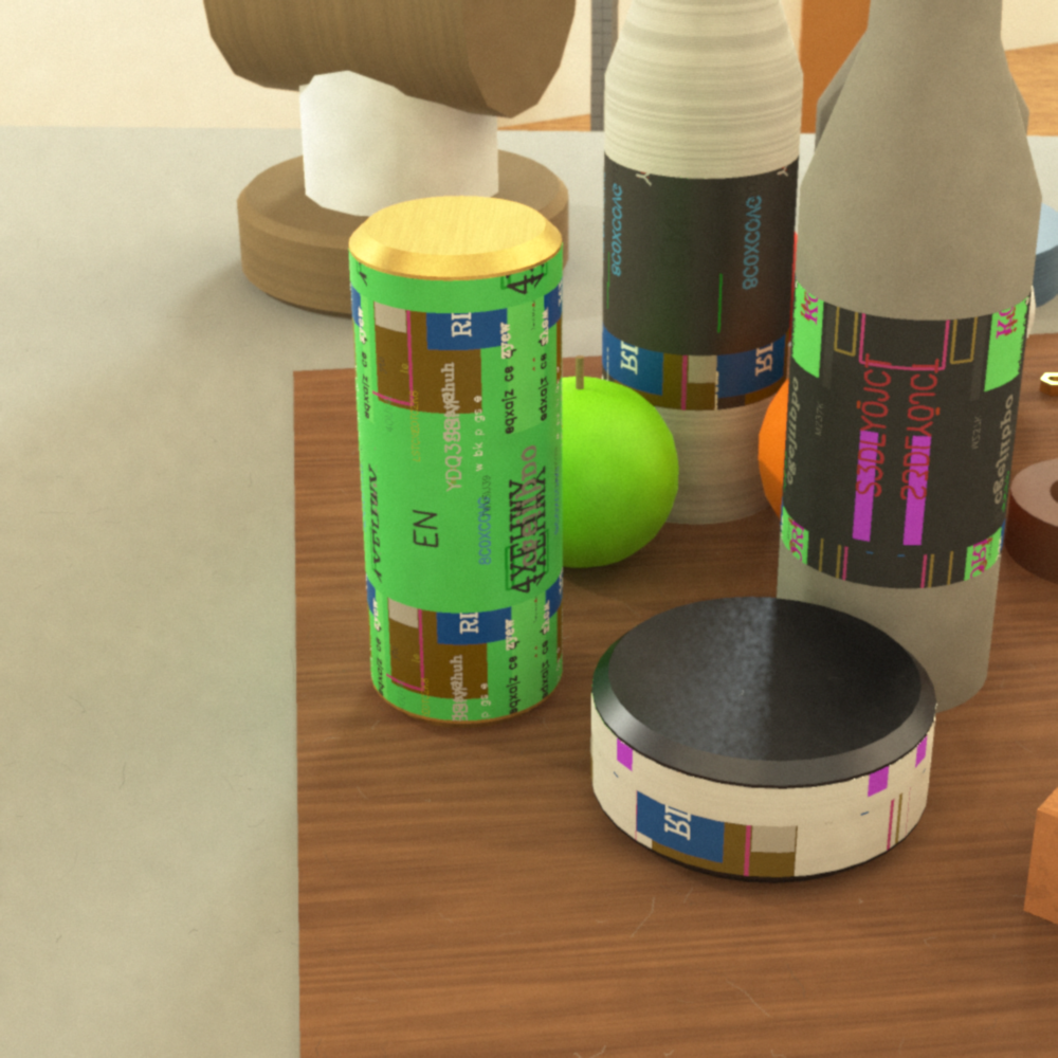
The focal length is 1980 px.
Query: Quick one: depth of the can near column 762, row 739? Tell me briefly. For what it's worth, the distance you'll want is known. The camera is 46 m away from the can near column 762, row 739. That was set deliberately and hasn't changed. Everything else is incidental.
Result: 46 m can't be right. It looks like about 46 cm.
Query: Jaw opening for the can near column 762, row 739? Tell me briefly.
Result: My estimate is 8 cm.
